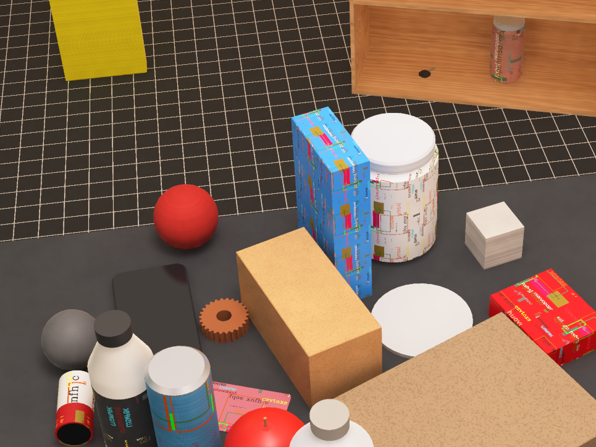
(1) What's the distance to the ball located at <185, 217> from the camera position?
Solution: It's about 126.7 centimeters away.
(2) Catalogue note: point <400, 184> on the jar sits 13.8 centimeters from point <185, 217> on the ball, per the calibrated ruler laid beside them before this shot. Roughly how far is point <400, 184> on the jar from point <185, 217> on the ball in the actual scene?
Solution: No need to estimate: it's 13.8 centimeters.
